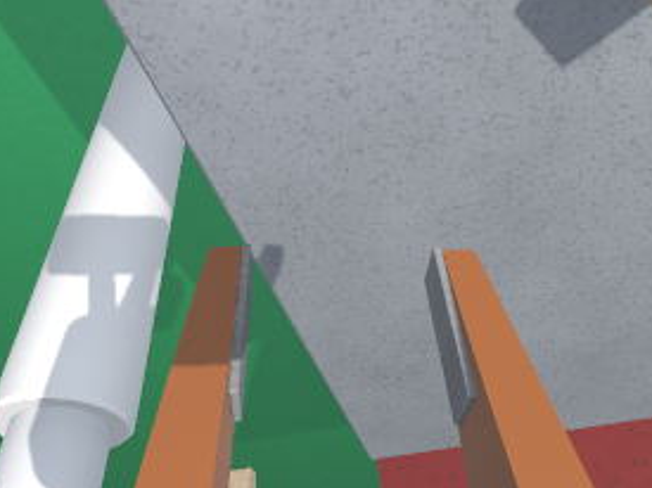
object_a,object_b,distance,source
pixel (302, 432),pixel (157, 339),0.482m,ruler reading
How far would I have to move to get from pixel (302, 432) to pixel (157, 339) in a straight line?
0.482m
